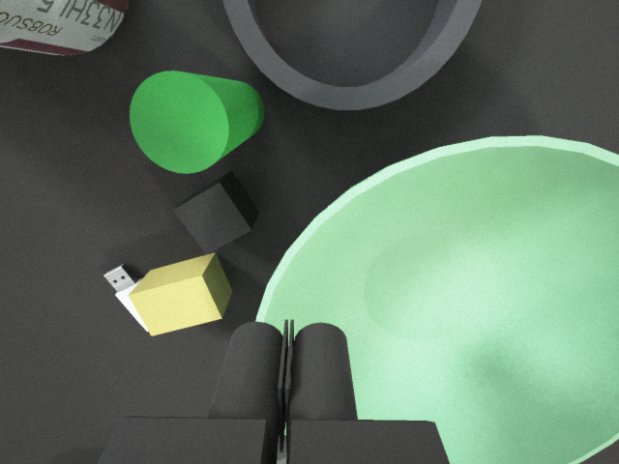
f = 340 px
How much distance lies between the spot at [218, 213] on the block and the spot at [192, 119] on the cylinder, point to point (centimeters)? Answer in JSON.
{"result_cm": 6.5}

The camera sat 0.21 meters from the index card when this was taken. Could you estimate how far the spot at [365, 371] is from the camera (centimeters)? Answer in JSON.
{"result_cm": 19.4}

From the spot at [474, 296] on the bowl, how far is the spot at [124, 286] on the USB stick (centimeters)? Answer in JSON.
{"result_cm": 19.1}

